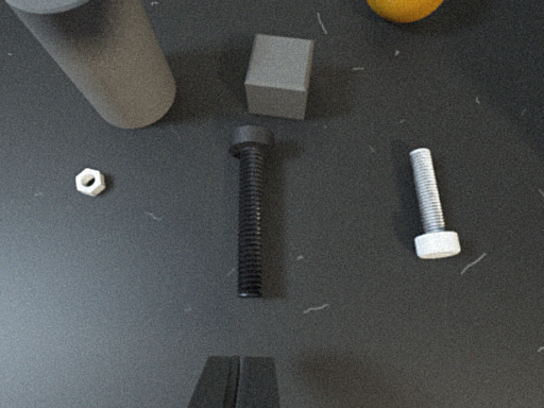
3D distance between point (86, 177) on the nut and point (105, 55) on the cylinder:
2.3 in
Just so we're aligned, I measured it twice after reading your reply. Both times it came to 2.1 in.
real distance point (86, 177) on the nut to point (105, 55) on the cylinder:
2.1 in
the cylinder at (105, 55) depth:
5 in
